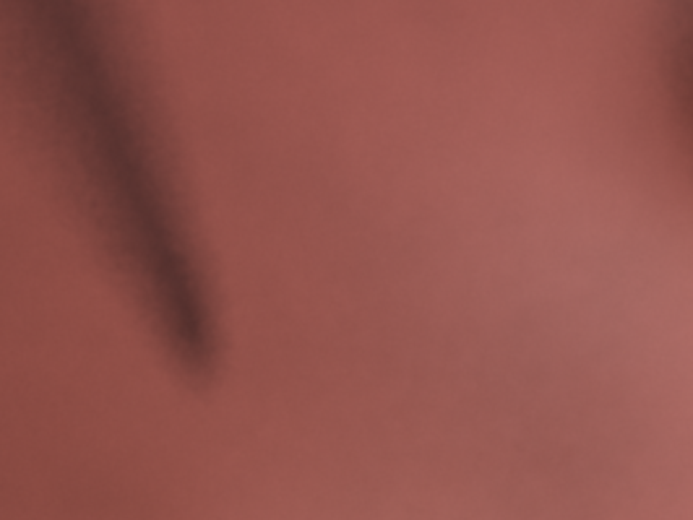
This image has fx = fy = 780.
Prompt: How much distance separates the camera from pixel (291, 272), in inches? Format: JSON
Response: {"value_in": 6}

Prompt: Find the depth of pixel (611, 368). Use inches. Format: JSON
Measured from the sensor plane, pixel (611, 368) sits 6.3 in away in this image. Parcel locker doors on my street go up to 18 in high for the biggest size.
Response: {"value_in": 6.3}

